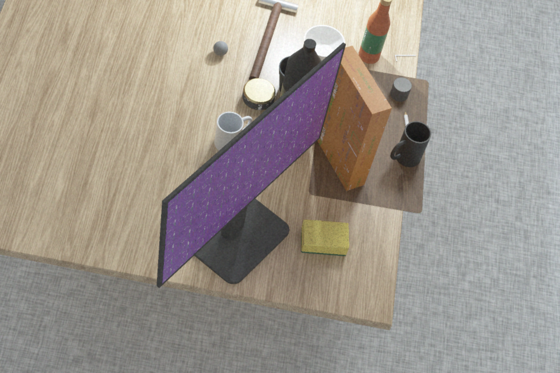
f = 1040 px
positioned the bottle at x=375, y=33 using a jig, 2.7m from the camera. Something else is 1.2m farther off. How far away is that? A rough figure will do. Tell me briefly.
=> That comes to 3.9m.
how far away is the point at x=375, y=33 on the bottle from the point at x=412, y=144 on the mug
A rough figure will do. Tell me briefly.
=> It comes to 0.3m.
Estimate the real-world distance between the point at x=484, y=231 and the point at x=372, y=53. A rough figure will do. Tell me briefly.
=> I get 0.8m.
